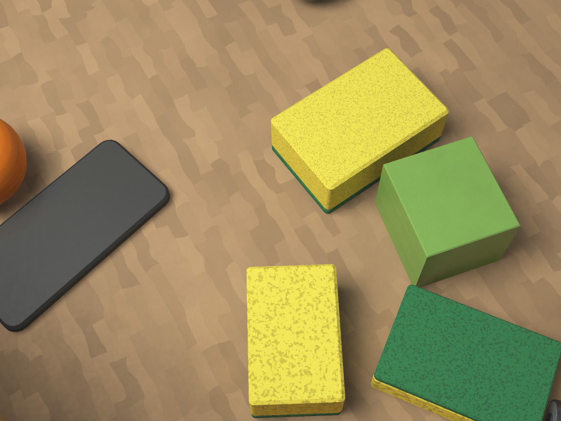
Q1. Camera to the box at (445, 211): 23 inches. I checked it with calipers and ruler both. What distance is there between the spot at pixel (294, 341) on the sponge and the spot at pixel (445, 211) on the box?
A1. Around 5.6 inches.

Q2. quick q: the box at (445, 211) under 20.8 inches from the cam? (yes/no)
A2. No.

